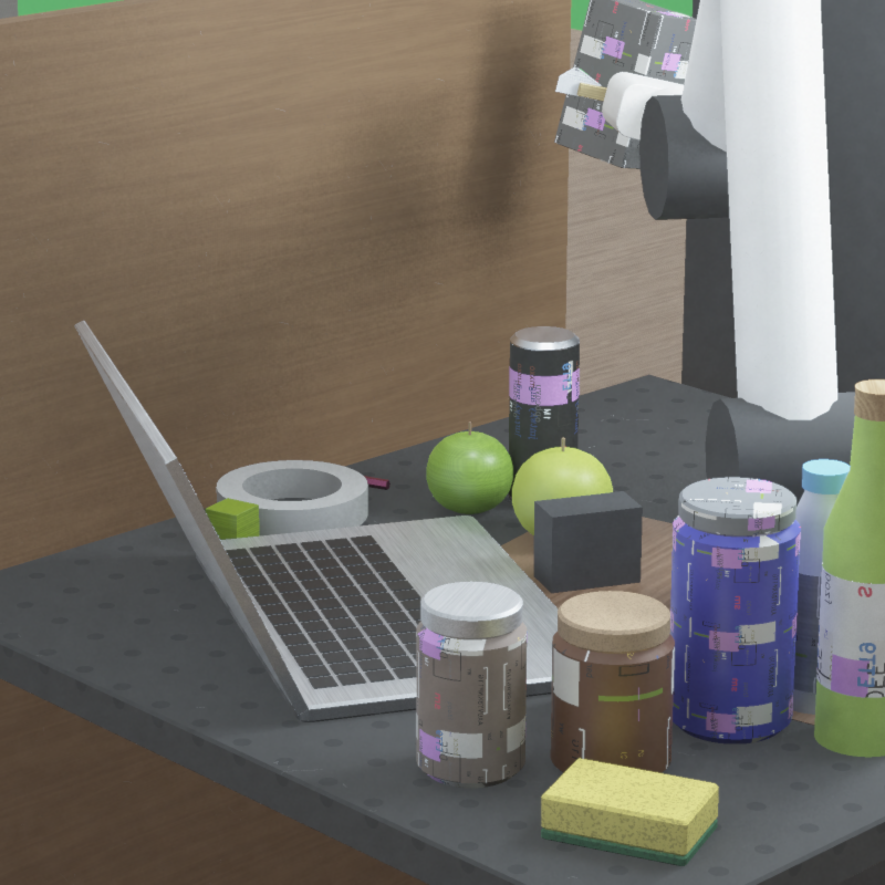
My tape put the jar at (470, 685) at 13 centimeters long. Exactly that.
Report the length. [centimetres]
13 centimeters end to end.
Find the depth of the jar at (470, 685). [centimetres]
184 centimeters.
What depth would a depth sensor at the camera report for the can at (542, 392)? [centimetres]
233 centimeters.
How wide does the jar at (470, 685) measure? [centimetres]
7 centimeters
